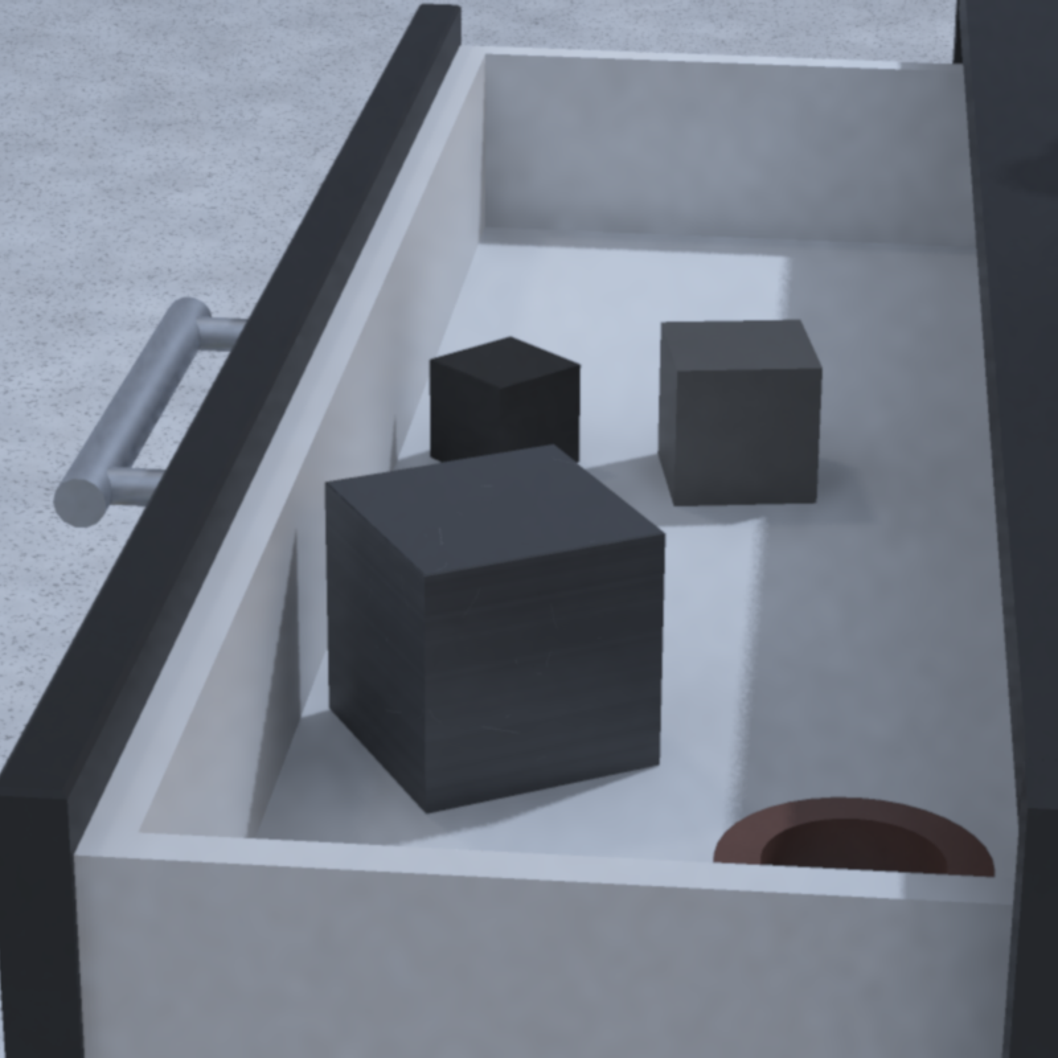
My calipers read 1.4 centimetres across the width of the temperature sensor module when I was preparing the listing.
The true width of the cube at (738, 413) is 4 centimetres.
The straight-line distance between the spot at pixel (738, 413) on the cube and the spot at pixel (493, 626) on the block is 16 centimetres.
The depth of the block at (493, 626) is 61 centimetres.
